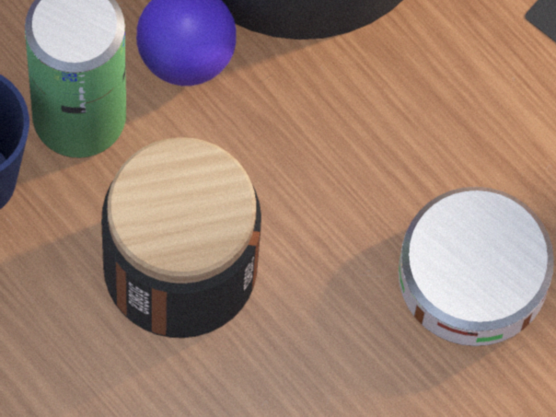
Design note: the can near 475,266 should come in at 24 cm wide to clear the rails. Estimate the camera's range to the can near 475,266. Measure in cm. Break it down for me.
Real span ~ 8.4 cm
Opposite edges: (401, 247), (549, 284)
Span in the image = sqrt((549 - 401)**2 + (284 - 247)**2) = 153 px
Focal length ~ 3440 px
Depth = focal length * real span / span in the image = 3440 * 8.4 / 153 = 188.9 cm
